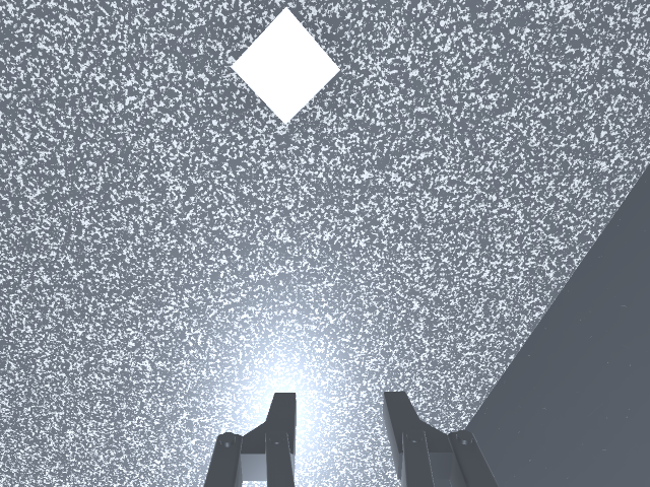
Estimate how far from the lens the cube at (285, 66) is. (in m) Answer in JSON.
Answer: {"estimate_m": 0.215}
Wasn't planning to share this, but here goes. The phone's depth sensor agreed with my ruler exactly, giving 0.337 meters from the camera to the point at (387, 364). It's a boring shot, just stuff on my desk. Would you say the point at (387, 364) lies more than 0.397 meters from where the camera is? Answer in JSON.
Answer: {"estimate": false}
